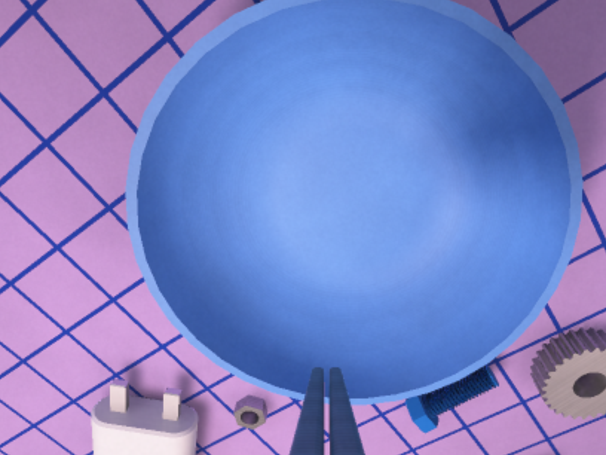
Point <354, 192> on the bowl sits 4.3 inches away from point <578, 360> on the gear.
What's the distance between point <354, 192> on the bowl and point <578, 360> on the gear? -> 4.3 inches
